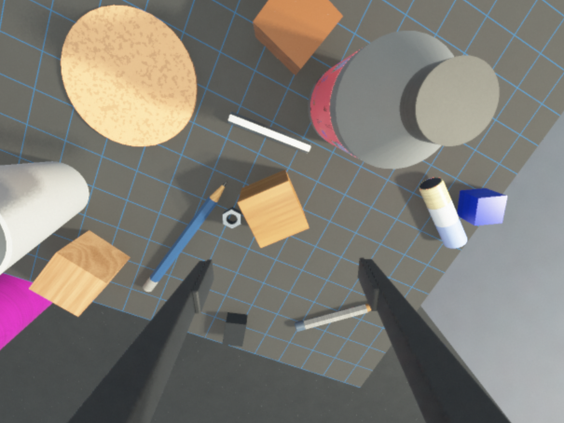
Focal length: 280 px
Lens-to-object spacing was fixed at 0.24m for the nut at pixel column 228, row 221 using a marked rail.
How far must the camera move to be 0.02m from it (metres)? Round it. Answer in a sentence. That would be 0.22m.
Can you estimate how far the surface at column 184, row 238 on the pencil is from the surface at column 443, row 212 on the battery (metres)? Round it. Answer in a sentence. I get 0.21m.
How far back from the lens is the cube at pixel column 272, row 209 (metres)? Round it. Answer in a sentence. That's 0.2m.
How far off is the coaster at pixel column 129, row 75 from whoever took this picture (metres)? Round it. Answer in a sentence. It's 0.2m away.
